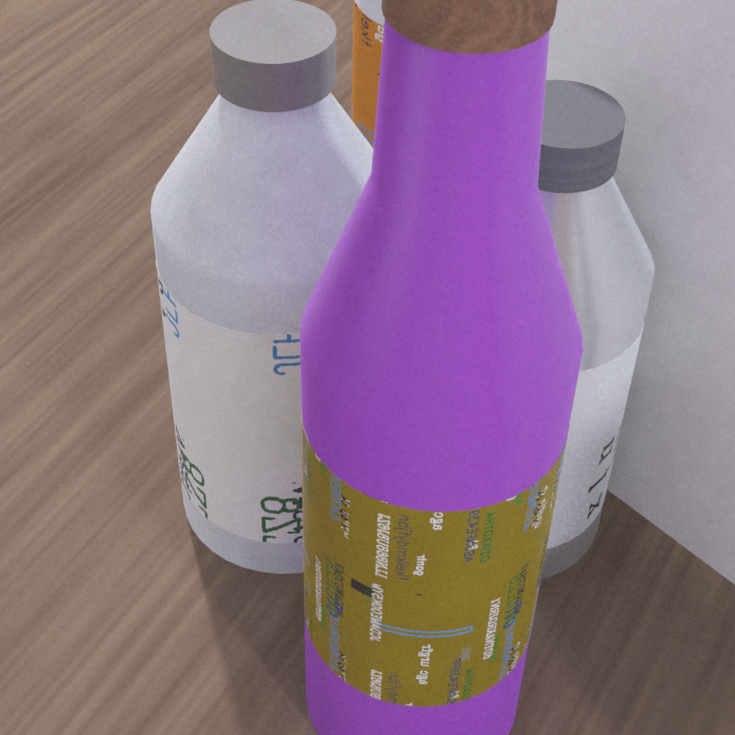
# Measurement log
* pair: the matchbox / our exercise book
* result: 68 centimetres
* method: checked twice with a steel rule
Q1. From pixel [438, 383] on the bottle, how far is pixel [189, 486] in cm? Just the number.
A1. 16.4

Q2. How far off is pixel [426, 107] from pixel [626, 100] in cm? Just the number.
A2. 13.6

